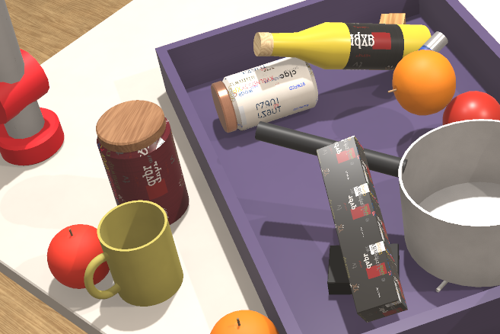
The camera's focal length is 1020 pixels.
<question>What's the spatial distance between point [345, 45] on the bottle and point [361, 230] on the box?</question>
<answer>Approximately 0.336 m.</answer>
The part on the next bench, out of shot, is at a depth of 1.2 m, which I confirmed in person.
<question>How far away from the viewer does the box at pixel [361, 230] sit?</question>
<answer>It's about 1.056 m away.</answer>
